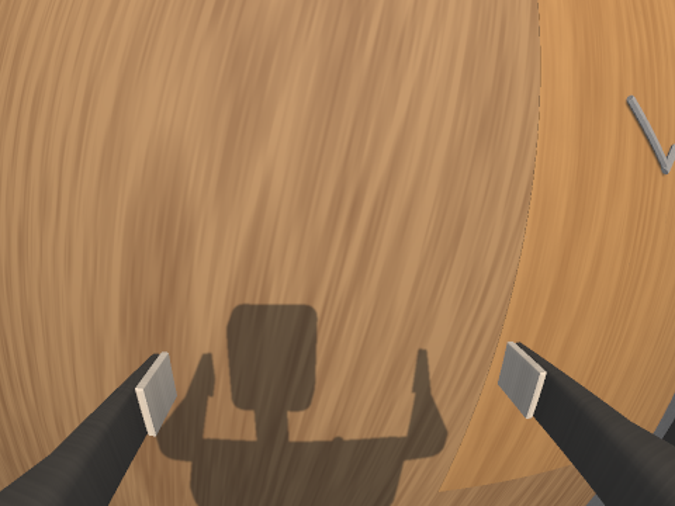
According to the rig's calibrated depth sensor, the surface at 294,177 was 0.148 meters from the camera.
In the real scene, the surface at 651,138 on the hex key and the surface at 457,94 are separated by 0.144 meters, point to point.
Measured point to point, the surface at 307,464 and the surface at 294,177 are 0.164 meters apart.
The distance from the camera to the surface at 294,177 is 0.148 meters.
